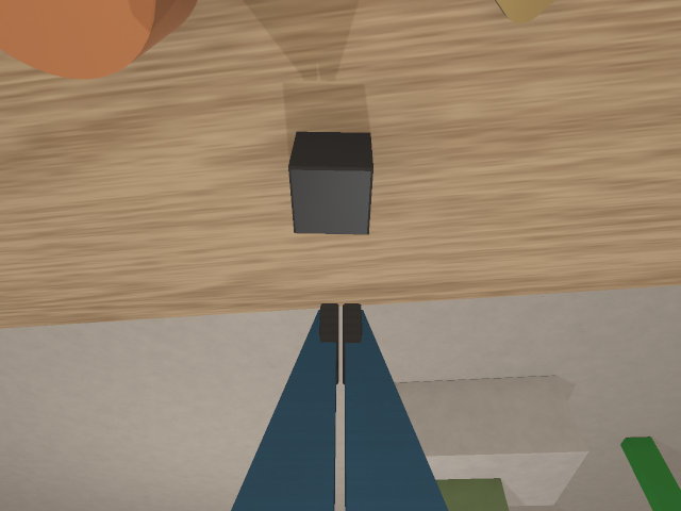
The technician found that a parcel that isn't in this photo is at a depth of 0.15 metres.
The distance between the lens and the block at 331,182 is 0.139 metres.
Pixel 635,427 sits 1.841 metres from the camera.
